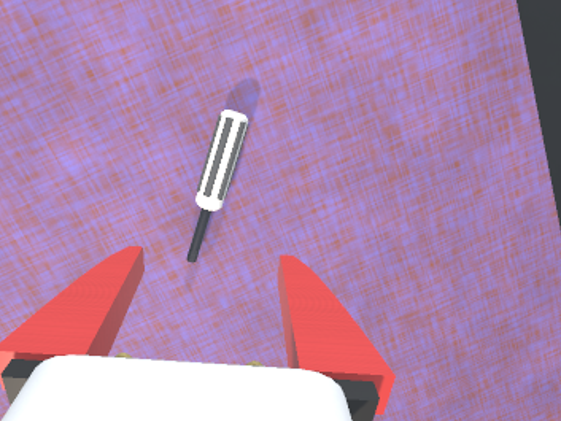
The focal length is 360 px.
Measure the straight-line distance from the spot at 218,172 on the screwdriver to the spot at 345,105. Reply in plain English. The Euclidean distance from the spot at 218,172 on the screwdriver to the spot at 345,105 measures 10.9 cm.
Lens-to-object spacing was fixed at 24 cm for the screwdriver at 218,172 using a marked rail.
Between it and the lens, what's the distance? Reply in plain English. The distance between the lens and the screwdriver at 218,172 is 24 cm.
